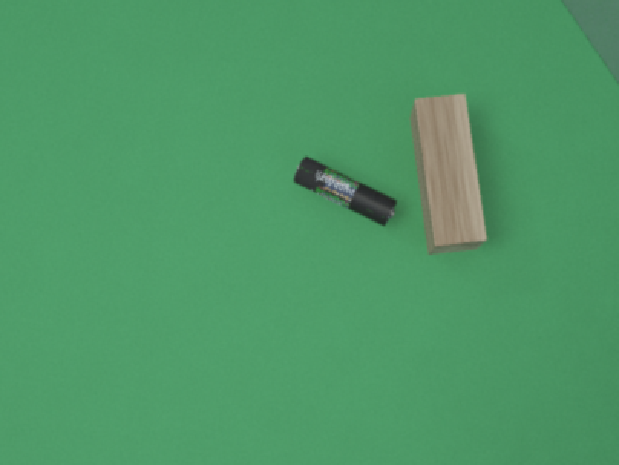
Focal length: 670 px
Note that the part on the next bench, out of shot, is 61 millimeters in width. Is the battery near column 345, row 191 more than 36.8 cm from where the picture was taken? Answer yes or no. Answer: No.
